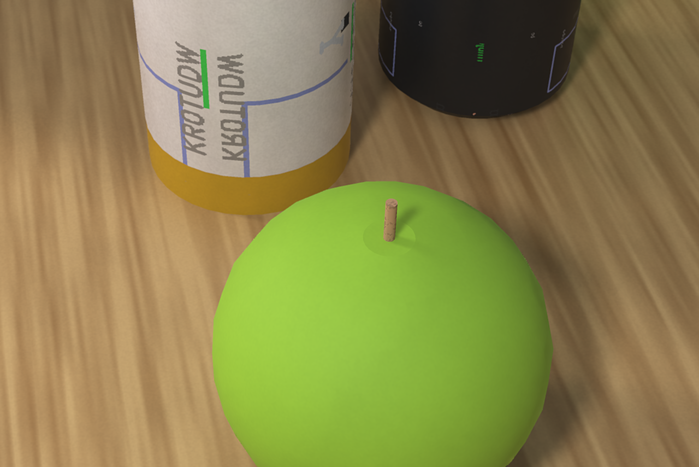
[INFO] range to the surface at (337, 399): 27 cm
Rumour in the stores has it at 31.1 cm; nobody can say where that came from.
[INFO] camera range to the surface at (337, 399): 27 cm
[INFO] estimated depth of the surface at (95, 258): 37.3 cm
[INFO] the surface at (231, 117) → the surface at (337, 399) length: 11.6 cm
